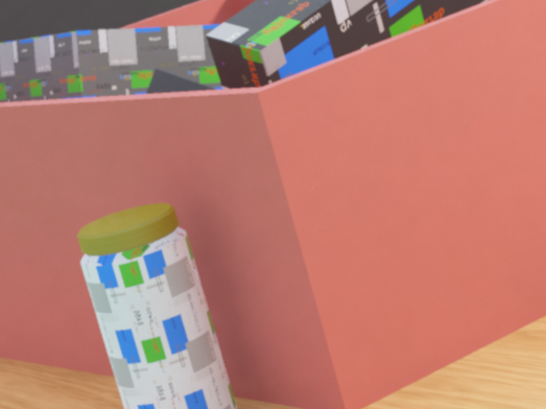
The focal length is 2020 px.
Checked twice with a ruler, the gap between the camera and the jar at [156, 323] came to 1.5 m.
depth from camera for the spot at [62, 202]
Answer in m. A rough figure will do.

1.7 m

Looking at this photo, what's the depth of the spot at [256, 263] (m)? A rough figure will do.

1.5 m

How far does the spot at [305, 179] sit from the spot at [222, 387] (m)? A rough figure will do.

0.2 m

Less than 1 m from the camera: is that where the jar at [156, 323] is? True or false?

false

